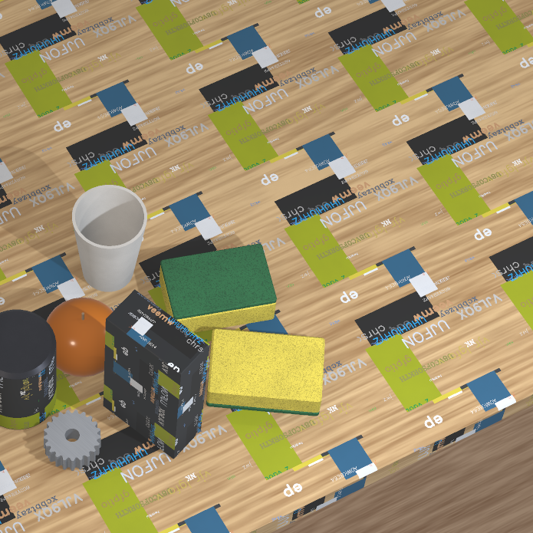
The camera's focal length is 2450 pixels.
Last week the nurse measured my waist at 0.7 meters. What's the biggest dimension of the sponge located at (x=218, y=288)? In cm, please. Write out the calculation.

Depth ≈ 237.2 cm
Opposite edges: (164, 298), (272, 280)
Size in the image = √((272 − 164)² + (298 − 280)²) = 109 px
Physical size = depth × size in the image / focal length = 237.2 × 109 / 2450 = 10.6 cm
